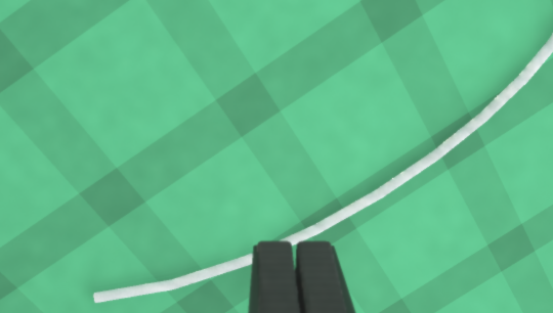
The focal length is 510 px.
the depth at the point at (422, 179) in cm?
20.5 centimetres
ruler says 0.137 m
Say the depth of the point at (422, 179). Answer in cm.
13.7 centimetres
